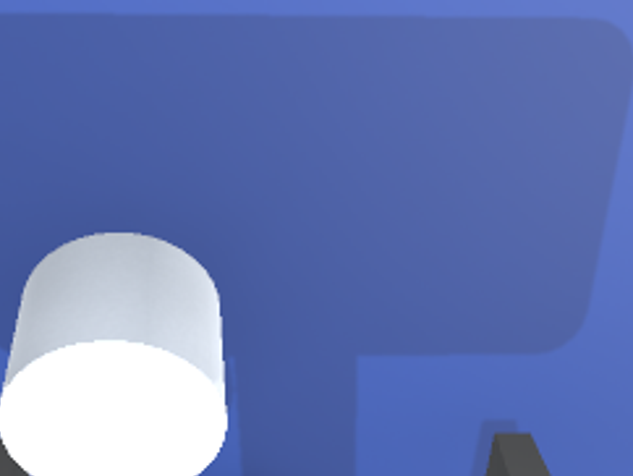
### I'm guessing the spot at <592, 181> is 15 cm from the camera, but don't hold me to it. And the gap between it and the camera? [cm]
13 cm

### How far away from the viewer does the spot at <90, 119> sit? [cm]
11 cm

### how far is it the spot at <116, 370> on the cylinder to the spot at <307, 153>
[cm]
4 cm

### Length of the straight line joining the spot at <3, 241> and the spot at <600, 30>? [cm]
8 cm

